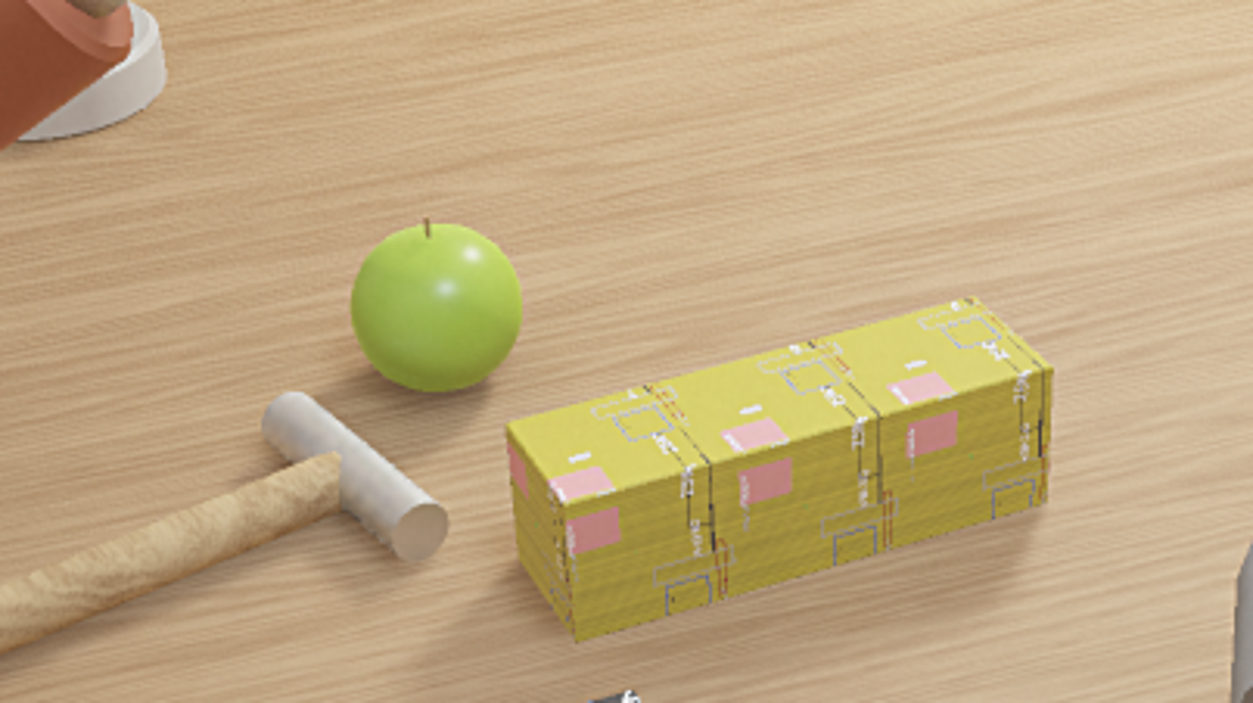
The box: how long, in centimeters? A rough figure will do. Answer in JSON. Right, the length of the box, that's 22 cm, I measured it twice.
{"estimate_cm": 22}

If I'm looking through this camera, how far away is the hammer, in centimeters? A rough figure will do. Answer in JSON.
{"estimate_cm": 102}

